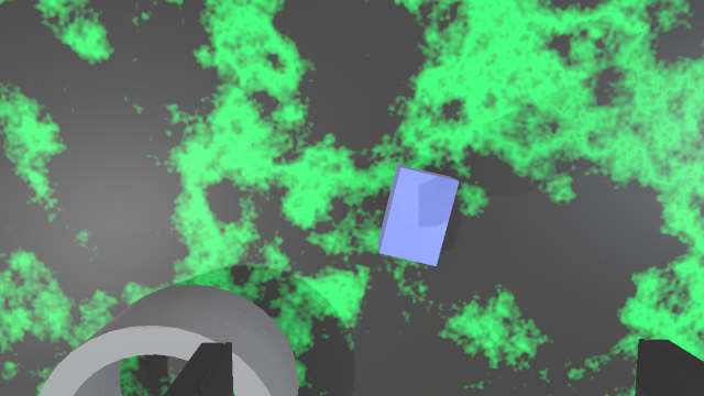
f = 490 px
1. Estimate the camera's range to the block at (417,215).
208mm
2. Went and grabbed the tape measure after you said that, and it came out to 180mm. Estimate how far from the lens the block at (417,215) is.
180mm
